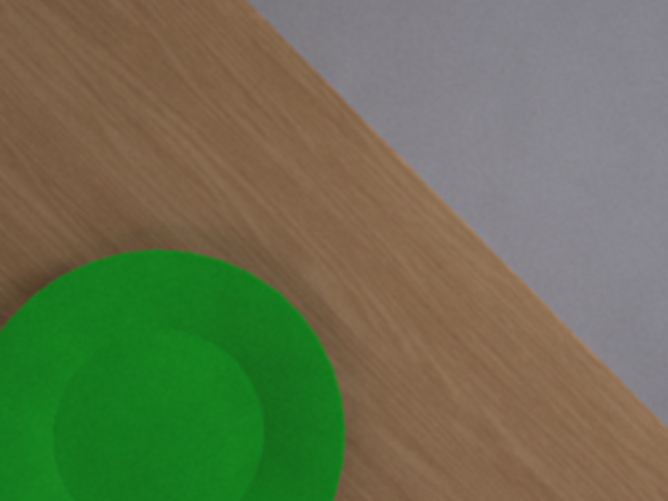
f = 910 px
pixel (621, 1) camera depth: 118 cm
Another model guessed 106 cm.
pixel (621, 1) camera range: 118 cm
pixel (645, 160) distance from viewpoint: 118 cm
